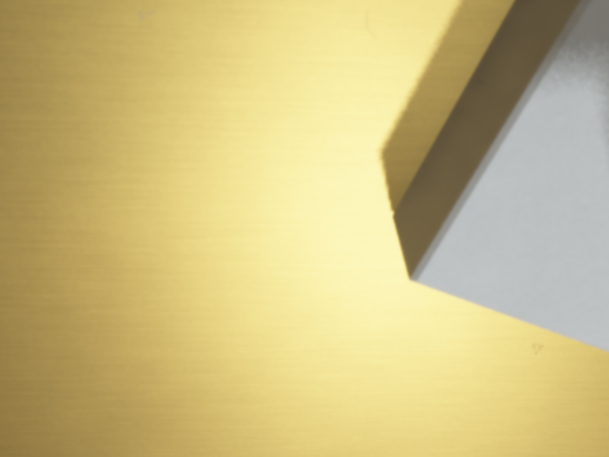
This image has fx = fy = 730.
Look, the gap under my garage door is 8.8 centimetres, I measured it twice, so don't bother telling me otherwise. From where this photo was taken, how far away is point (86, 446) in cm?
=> 14.9 centimetres.
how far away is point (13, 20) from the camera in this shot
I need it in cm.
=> 10.6 centimetres.
